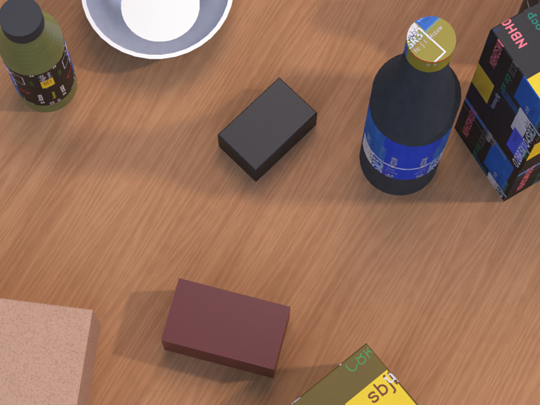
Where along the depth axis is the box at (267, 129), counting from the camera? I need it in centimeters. 108.5
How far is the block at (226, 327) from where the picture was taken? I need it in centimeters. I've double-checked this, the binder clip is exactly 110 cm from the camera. 103.5
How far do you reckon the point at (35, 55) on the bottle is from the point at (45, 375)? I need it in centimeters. 22.3
